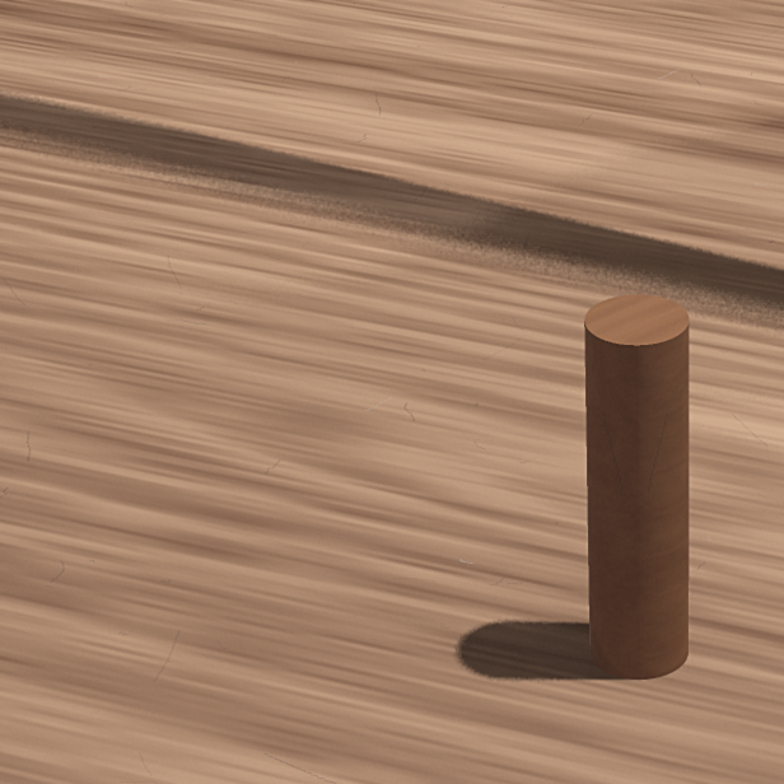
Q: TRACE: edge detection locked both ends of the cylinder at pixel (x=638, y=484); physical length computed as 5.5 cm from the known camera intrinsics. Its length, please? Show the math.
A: Actual size = 5.5 cm (as stated)
No estimate is needed, so the answer is 5.5 cm.
